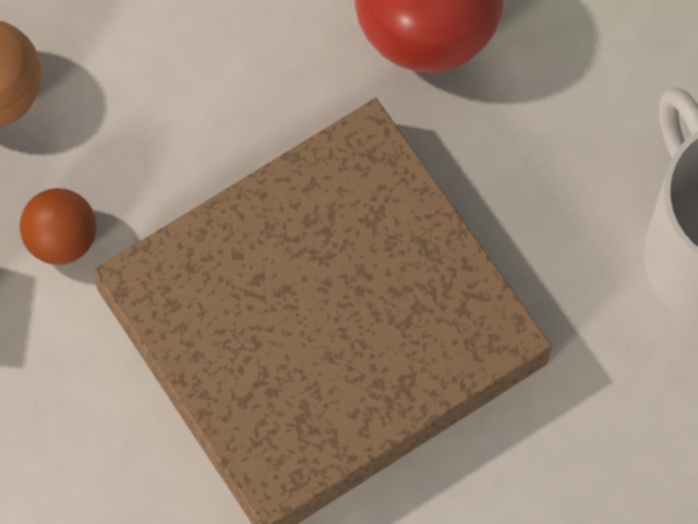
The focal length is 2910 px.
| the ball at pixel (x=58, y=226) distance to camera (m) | 1.5 |
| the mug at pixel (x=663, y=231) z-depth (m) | 1.4 |
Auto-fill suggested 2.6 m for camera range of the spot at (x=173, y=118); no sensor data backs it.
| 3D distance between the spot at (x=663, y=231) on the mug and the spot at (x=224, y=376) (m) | 0.2 |
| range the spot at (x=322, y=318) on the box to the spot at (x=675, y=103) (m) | 0.2 |
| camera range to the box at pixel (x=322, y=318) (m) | 1.5 |
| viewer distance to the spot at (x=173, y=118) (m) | 1.5 |
